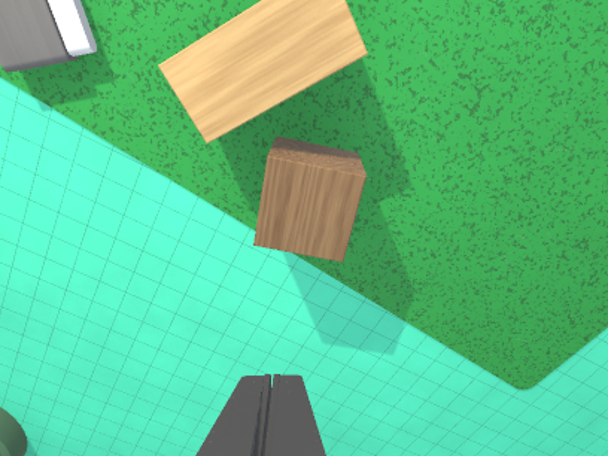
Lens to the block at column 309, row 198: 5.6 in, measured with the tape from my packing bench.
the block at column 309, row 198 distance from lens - 5.6 in
